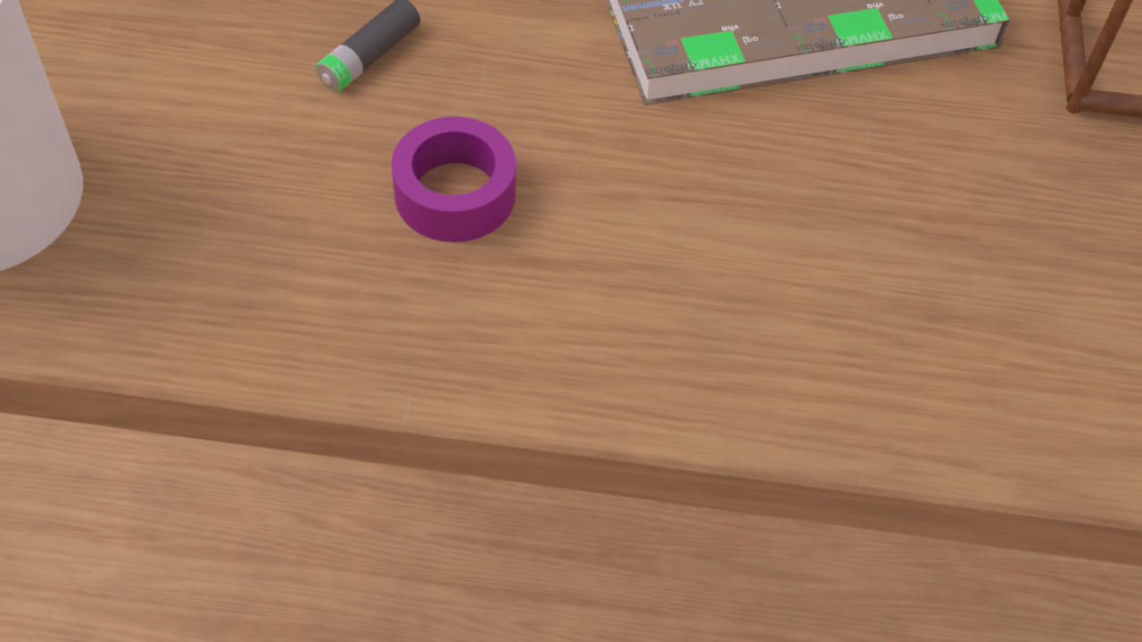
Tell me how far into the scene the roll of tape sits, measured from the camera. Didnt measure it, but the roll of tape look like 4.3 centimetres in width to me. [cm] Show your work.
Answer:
Actual span ≈ 4.6 cm
Endpoints: (393, 179), (515, 179)
Apparent span = 515 - 393 = 122 px
Focal length ≈ 1440 px
Distance = focal length × actual span / apparent span = 1440 × 4.6 / 122 = 54.3 cm
